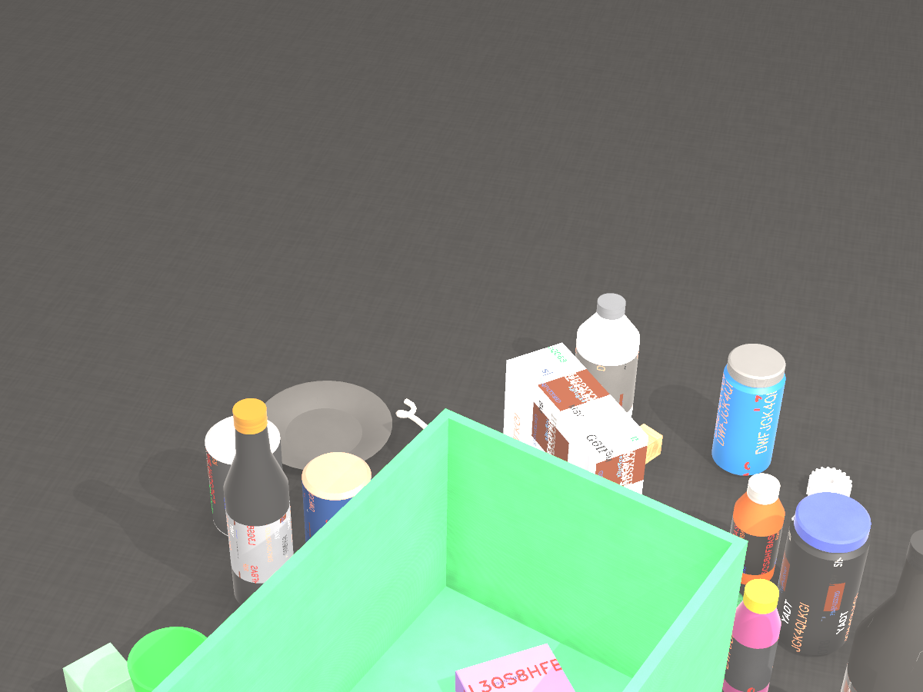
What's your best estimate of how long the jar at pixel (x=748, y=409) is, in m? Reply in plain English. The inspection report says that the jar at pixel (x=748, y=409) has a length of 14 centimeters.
Along its longest axis, the jar at pixel (x=748, y=409) measures 0.14 m.

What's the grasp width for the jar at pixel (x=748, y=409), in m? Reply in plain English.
The jar at pixel (x=748, y=409) has a width of 0.06 m.

